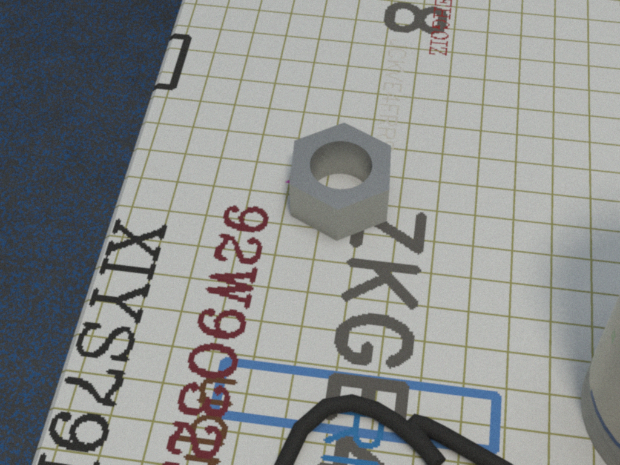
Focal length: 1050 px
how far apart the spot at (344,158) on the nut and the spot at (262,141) 0.04m
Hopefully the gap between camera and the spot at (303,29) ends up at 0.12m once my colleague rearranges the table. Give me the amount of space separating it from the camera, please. 0.483m
